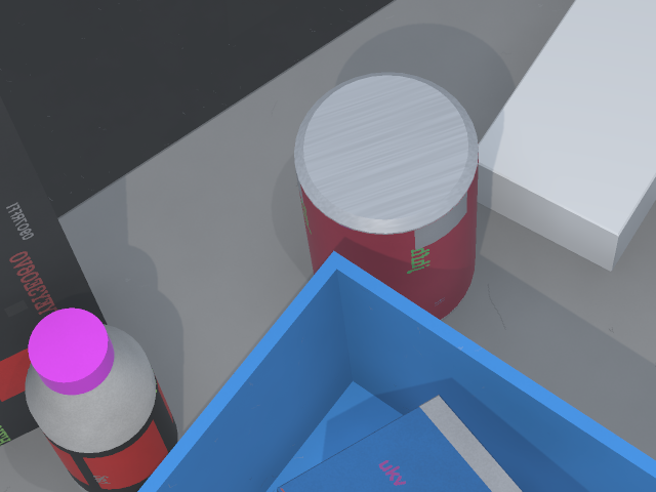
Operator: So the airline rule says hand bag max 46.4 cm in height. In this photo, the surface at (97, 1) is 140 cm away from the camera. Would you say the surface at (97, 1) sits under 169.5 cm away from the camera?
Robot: yes
